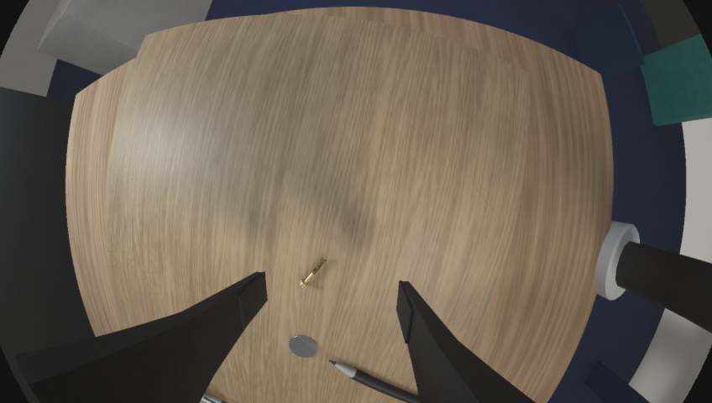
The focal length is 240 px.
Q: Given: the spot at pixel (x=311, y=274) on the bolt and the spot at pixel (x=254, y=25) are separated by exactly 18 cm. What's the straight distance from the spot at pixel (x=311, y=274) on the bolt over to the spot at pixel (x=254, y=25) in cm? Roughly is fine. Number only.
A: 18
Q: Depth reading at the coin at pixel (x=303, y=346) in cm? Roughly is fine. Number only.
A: 14
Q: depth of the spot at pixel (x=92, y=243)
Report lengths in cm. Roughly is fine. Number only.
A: 15
